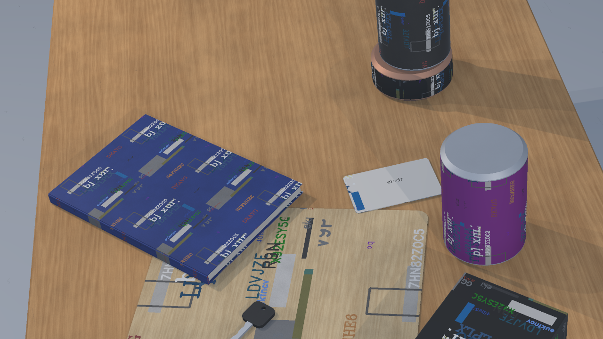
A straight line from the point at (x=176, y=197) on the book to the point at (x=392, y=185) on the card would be 20.8 cm long.
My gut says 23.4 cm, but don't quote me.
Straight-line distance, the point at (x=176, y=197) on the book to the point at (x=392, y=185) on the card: 20.8 cm.
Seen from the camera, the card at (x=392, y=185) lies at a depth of 116.6 cm.
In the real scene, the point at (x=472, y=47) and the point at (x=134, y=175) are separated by 39.5 cm, point to point.
